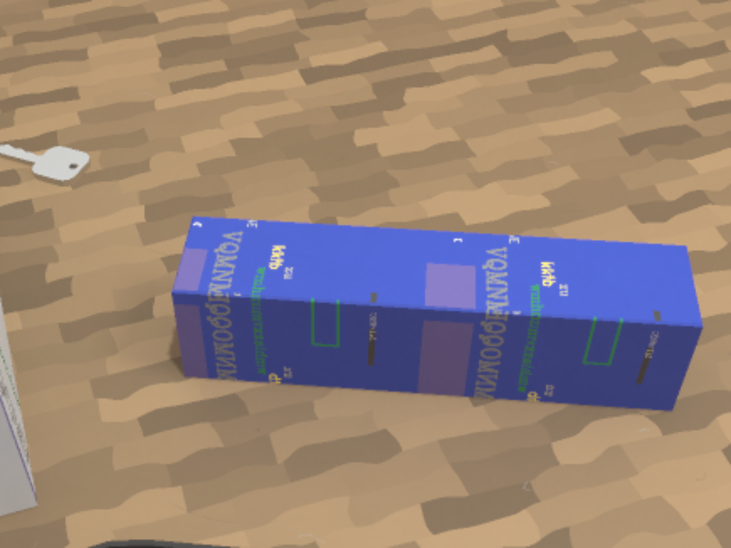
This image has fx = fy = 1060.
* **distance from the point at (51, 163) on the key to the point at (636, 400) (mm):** 271
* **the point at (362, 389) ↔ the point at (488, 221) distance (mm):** 109
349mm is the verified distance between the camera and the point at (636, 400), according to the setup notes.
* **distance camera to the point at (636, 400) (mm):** 349
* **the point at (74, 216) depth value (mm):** 417
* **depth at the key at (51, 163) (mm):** 435
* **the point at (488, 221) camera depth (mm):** 419
